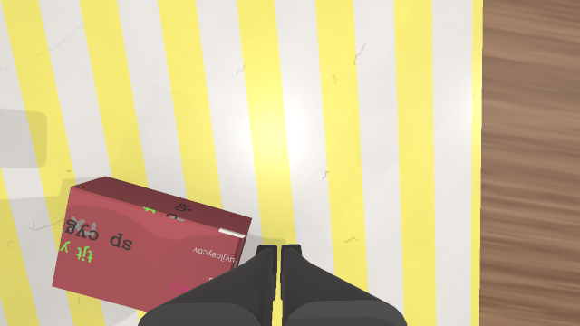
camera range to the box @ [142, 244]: 0.12 m.
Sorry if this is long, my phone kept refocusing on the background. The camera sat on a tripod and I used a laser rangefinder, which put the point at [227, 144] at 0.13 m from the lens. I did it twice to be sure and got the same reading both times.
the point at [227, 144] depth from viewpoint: 0.13 m.
